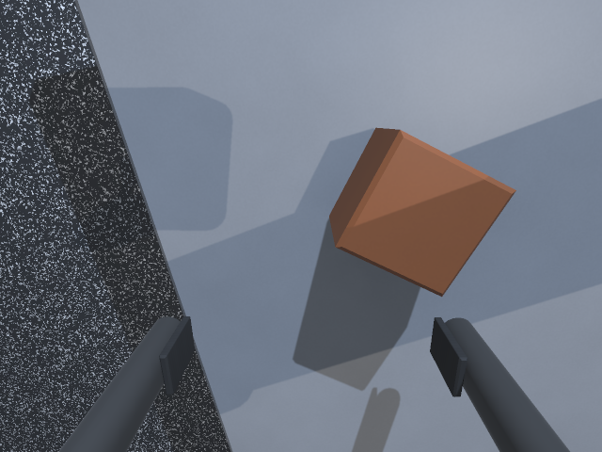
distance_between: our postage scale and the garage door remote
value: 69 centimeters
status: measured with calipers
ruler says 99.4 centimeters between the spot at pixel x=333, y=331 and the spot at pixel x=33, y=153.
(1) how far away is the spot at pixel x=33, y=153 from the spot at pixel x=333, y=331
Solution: 99.4 centimeters
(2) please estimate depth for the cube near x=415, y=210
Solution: 7.9 centimeters
